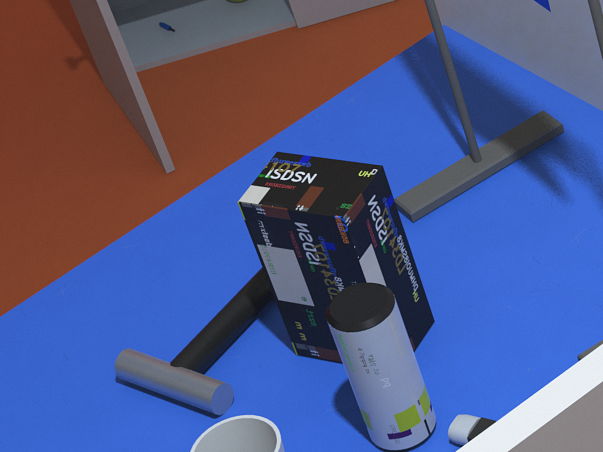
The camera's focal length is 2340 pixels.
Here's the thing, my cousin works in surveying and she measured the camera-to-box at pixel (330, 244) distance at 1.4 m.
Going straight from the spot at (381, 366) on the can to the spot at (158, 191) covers 1.36 m.
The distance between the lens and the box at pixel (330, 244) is 1.4 m.
